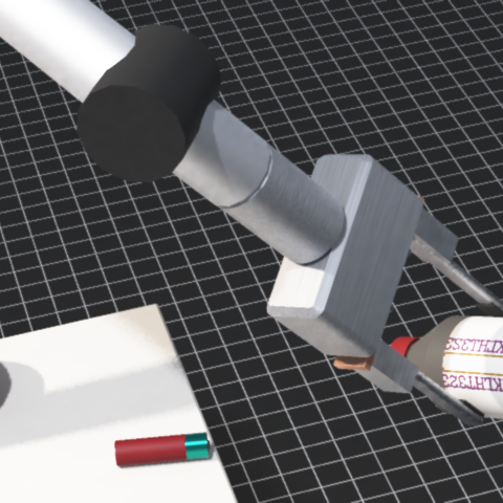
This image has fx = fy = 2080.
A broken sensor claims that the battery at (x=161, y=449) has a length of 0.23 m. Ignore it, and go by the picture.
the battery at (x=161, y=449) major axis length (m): 0.07
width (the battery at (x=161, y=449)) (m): 0.02
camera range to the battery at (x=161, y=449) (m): 1.45
